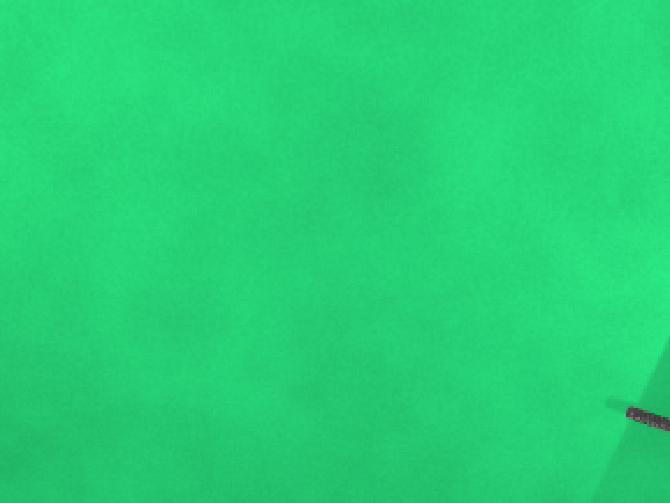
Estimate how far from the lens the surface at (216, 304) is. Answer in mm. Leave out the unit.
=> 187
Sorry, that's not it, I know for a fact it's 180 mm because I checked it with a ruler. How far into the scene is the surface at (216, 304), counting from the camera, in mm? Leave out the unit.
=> 180
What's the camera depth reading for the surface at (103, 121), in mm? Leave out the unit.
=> 175
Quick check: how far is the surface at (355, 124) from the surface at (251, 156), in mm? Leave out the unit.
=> 21
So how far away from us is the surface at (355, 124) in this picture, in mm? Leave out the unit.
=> 172
